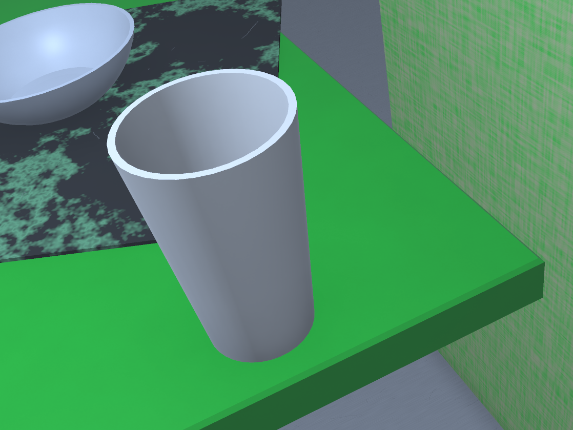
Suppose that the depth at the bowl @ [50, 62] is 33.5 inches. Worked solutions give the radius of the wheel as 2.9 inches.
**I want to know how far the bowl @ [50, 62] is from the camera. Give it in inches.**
33.5 inches

